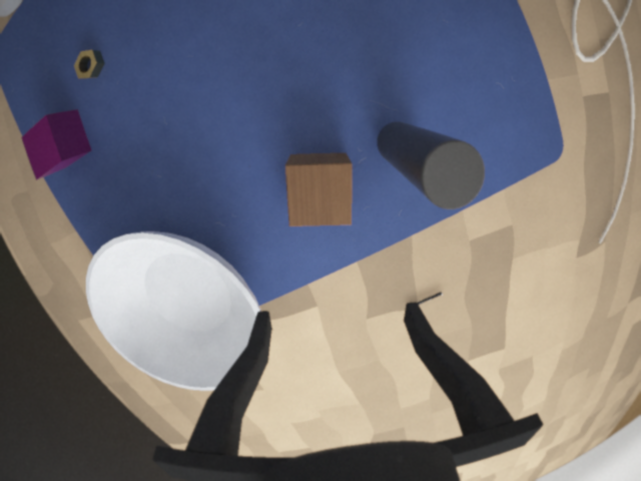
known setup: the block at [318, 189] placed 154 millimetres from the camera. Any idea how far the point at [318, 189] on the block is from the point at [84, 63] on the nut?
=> Approximately 182 millimetres
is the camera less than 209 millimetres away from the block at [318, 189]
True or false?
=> True
